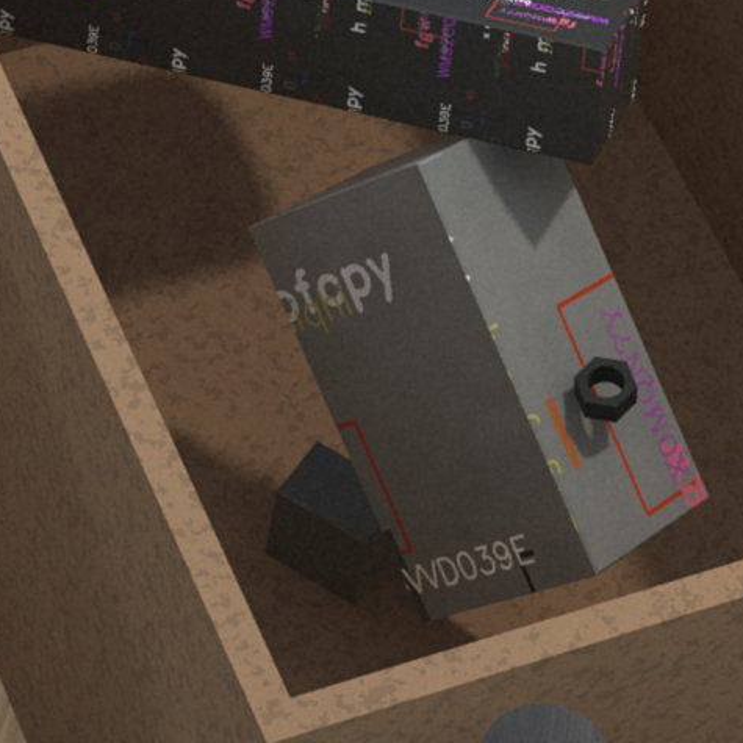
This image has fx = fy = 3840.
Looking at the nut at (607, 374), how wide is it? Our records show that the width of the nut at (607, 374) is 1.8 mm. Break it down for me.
1.8 mm can't be right, so I'll go by the picture.
Distance ≈ 110.5 cm
Endpoints: (575, 386), (636, 392)
Apparent span = √((636 - 575)² + (392 - 386)²) = 61 px
Actual span = distance × apparent span / focal length = 110.5 × 61 / 3840 = 1.8 cm
